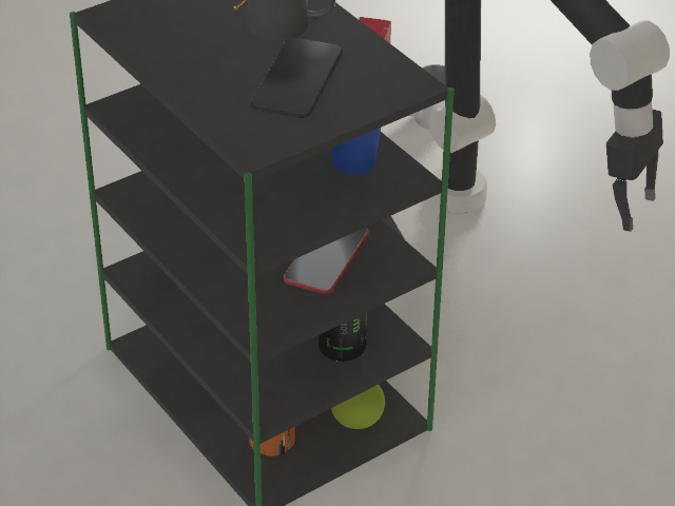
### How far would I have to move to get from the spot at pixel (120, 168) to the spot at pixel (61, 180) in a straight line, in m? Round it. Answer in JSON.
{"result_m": 0.1}

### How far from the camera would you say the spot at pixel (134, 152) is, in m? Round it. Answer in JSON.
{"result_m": 2.2}

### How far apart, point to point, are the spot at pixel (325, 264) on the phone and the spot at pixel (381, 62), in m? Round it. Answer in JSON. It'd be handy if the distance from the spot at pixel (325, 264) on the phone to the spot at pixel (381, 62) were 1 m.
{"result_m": 0.3}

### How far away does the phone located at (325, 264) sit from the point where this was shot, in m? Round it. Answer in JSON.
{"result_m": 2.3}

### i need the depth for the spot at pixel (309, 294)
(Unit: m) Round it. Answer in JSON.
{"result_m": 2.2}

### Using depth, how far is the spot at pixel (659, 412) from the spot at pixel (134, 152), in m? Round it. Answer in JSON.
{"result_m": 0.9}

